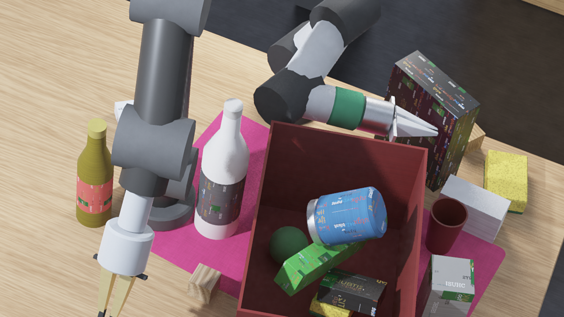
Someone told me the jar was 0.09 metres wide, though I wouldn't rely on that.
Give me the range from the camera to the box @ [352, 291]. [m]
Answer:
Roughly 2.2 metres.
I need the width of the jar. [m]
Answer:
Approximately 0.08 metres.
